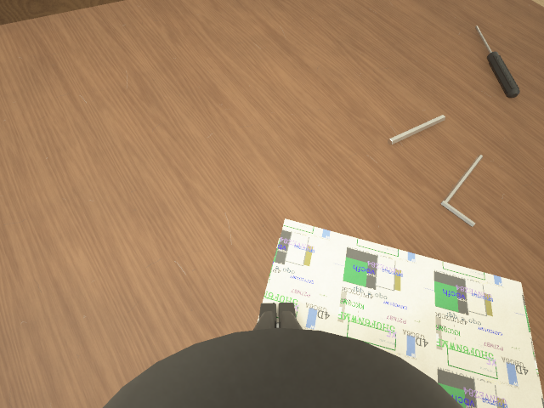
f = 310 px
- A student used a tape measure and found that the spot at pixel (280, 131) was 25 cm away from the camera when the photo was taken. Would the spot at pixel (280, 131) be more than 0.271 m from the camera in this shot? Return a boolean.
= false
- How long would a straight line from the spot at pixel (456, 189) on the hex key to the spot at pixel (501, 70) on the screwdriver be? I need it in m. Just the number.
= 0.175
